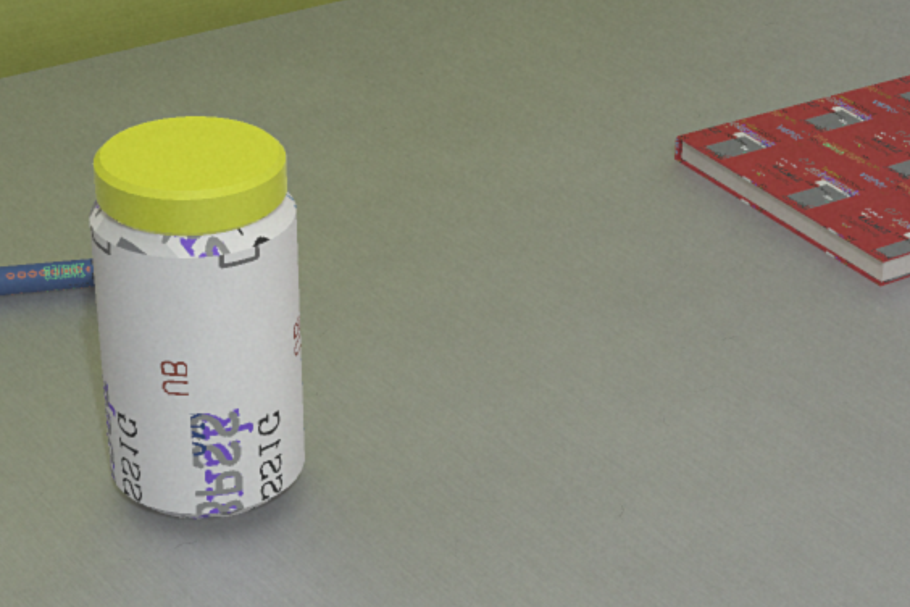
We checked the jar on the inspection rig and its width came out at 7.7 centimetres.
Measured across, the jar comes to 7.7 centimetres.
